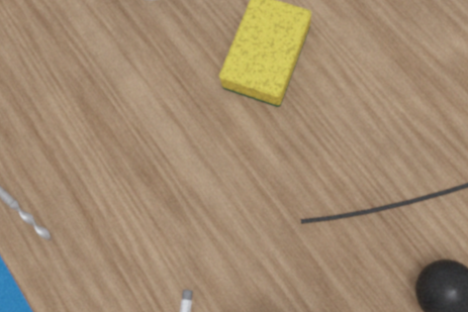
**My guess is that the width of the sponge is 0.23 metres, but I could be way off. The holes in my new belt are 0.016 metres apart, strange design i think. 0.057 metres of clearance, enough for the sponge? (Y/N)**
N.

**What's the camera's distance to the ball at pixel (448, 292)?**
0.553 metres.

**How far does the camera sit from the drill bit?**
0.663 metres.

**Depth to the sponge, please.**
0.664 metres.

